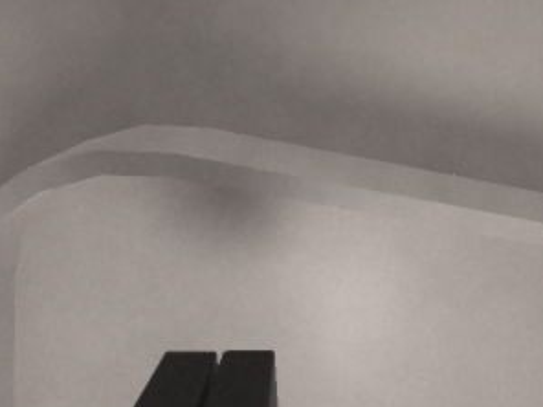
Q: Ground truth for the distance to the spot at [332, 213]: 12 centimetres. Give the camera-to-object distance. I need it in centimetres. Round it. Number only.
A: 12
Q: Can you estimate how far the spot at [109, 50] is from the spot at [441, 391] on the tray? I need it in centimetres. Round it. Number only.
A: 12
